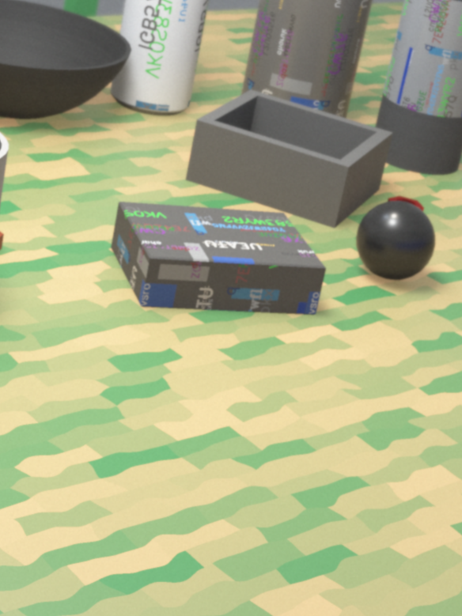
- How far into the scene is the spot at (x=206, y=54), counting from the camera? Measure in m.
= 1.229
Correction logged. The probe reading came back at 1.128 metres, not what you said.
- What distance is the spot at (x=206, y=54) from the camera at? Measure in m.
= 1.128
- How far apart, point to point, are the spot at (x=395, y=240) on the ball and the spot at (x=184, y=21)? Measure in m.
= 0.238
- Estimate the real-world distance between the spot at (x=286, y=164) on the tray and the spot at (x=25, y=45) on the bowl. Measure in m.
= 0.217
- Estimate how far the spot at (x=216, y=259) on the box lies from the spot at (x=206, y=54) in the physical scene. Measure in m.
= 0.419
